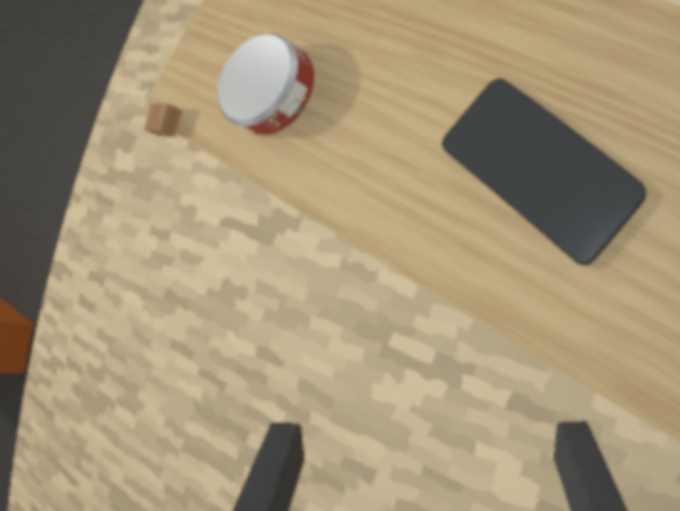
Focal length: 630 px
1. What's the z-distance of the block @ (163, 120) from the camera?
Around 581 millimetres
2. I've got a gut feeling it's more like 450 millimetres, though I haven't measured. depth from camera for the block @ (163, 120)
Around 581 millimetres
